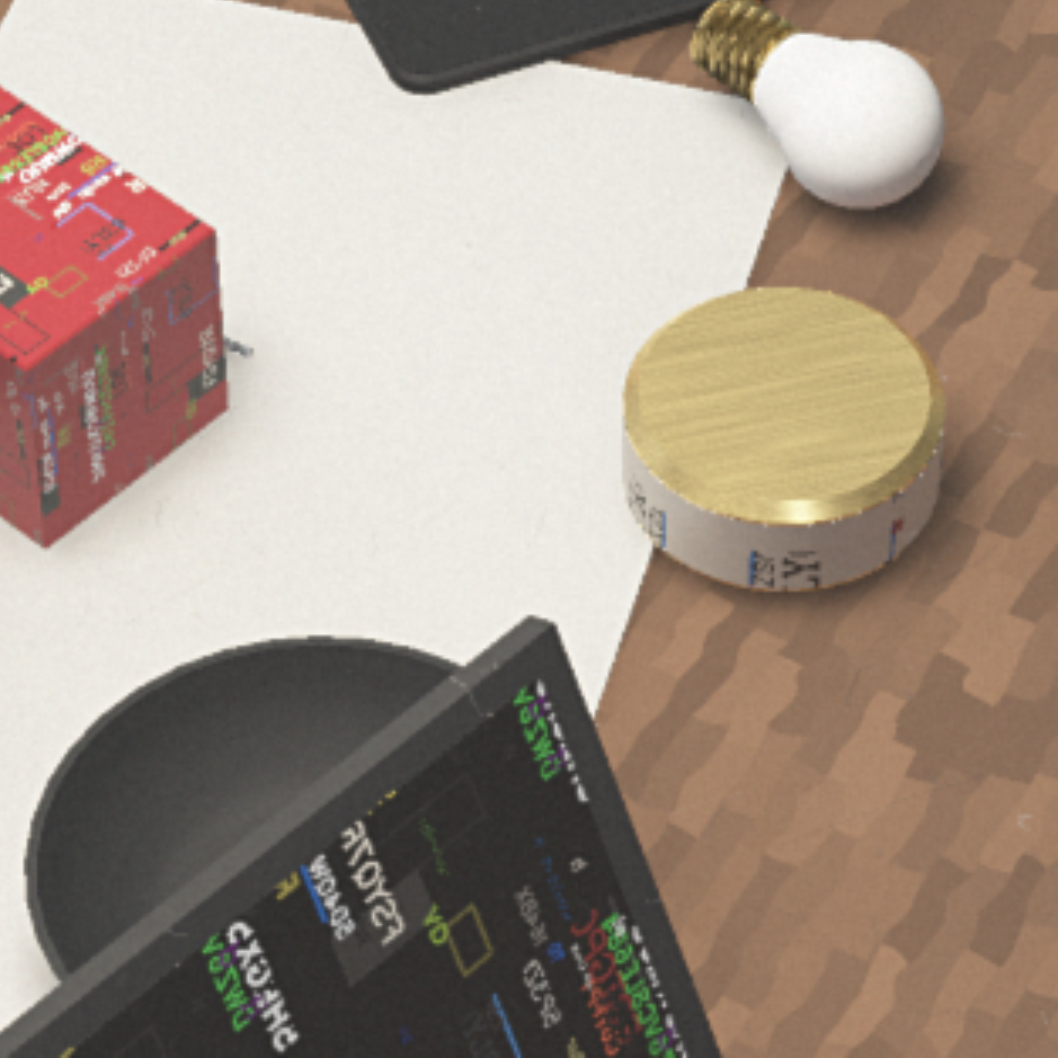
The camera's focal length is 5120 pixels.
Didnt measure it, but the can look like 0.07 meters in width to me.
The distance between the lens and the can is 1.33 meters.
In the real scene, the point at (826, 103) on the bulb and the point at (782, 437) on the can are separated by 0.12 meters, point to point.
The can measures 0.08 meters across.
